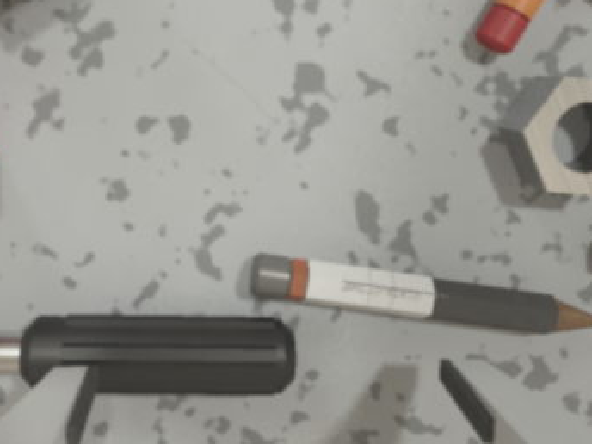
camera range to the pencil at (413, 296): 17.4 centimeters
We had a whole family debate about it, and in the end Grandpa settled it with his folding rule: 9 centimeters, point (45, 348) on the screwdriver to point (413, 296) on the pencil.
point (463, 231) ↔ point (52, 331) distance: 10.7 centimeters
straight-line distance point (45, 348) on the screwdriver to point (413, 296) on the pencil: 9 centimeters
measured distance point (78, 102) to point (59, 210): 2.8 centimeters
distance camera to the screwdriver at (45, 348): 16.7 centimeters
